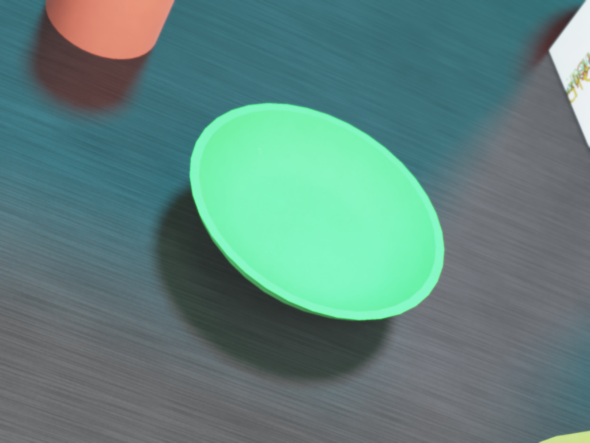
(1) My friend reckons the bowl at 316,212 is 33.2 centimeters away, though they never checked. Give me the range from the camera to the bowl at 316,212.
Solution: 42.7 centimeters
